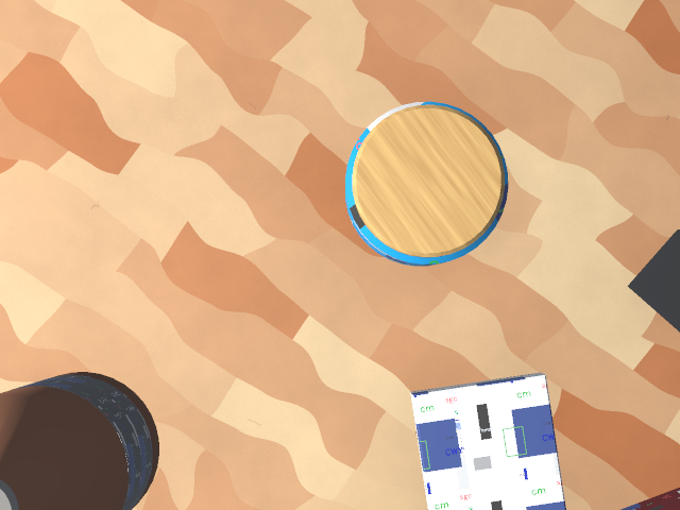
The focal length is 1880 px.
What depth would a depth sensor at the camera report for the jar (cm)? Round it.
96 cm.
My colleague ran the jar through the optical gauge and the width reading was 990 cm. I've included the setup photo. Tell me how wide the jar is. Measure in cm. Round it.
About 8 cm, going by the photo. Is 990 cm a typo?
